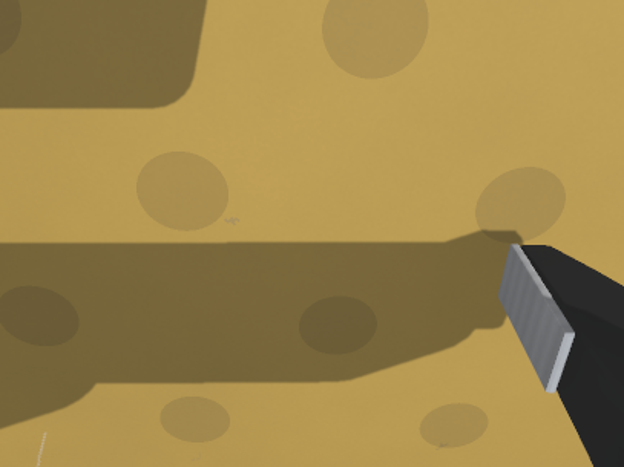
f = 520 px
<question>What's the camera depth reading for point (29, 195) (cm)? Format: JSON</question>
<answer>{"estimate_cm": 9.3}</answer>
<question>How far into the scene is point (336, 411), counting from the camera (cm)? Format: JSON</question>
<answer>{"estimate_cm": 12.8}</answer>
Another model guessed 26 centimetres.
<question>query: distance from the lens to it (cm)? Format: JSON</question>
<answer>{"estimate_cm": 12.8}</answer>
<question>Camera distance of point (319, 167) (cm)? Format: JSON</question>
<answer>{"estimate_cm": 9.2}</answer>
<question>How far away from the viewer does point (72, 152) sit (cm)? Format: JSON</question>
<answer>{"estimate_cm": 8.8}</answer>
